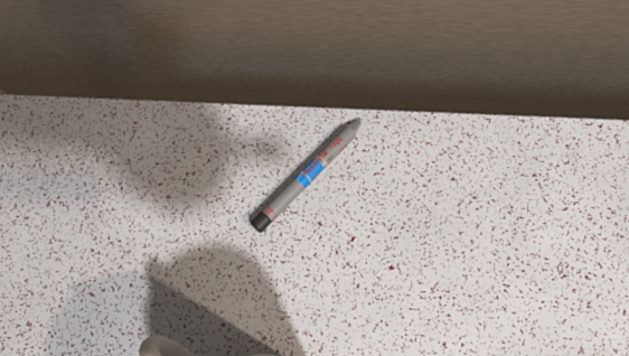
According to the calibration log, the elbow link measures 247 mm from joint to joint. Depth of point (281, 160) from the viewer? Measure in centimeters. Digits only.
32
